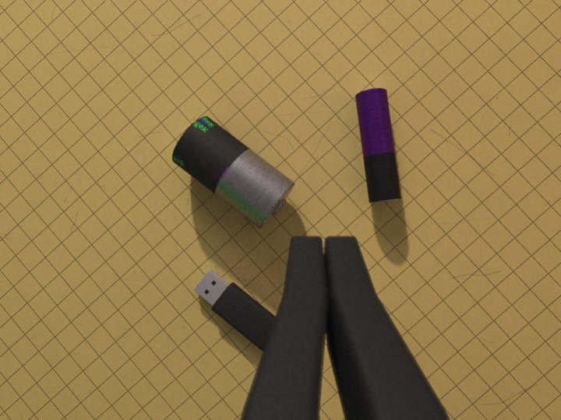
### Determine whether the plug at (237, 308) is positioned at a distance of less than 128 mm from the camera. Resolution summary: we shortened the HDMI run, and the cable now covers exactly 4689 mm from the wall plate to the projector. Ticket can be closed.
no

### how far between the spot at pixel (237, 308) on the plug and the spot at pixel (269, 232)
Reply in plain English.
Somewhere around 38 mm.

